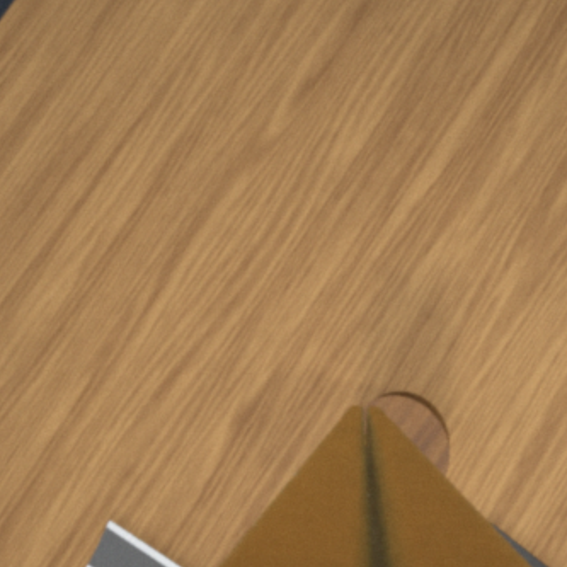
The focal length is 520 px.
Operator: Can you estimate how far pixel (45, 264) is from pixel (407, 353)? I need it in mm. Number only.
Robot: 181
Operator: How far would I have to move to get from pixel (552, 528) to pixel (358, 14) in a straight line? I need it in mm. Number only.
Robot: 235
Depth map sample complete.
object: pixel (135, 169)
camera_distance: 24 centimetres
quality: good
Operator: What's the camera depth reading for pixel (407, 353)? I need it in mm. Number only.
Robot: 192
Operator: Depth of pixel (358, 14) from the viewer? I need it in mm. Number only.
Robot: 218
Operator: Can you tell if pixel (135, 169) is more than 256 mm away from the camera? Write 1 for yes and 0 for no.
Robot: 0
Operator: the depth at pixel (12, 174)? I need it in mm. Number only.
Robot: 260
